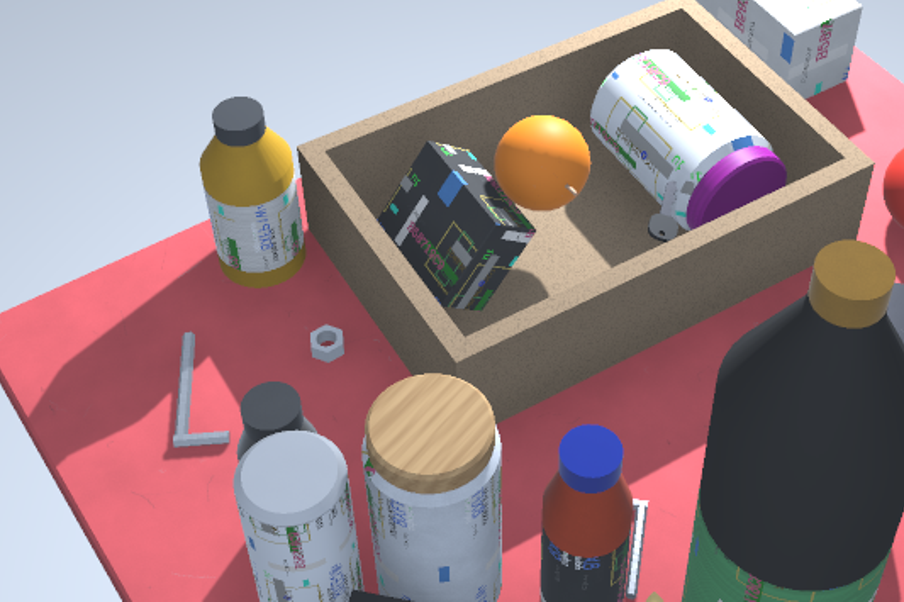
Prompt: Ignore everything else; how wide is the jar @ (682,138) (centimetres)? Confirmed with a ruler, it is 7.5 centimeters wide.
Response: 7.5 centimeters.

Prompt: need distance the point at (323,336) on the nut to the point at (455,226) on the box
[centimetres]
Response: 10.6 centimeters.

